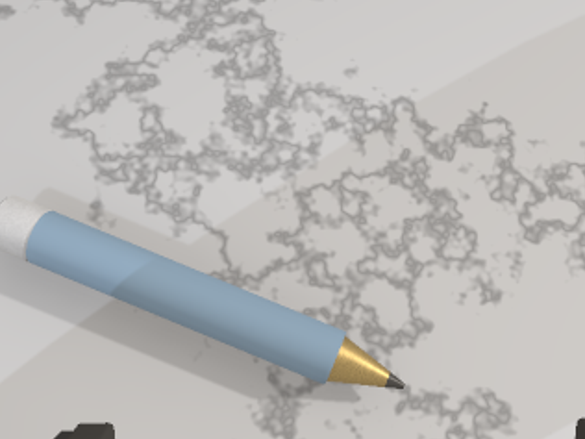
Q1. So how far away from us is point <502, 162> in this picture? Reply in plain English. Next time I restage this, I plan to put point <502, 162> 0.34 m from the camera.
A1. Approximately 0.276 m.

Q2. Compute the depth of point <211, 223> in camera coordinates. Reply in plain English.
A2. Its depth is about 0.263 m.

